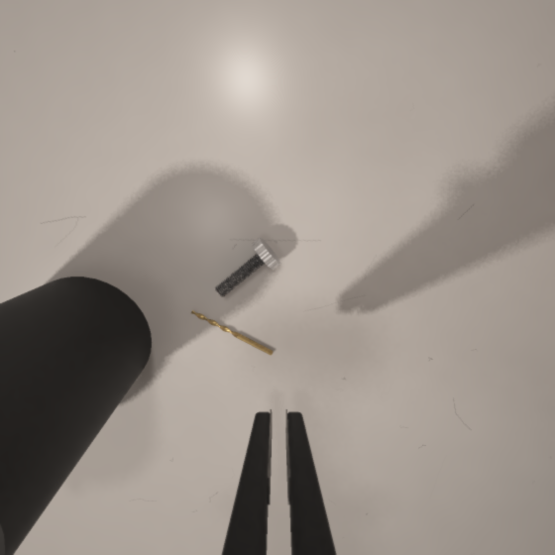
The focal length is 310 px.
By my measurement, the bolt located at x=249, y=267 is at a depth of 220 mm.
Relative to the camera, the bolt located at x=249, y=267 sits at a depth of 220 mm.
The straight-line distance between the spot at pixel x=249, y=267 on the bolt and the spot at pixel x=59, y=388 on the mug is 127 mm.
